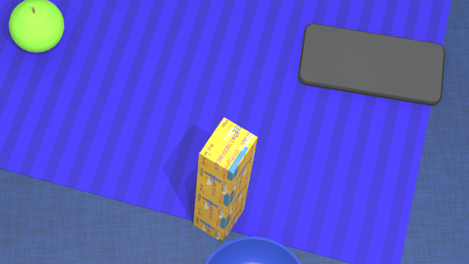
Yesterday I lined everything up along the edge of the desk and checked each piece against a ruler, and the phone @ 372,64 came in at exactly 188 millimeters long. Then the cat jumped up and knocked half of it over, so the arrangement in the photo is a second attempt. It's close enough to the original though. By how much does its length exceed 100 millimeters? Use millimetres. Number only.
88
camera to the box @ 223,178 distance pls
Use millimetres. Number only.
1163
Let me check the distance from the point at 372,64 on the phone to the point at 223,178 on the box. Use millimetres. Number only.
368
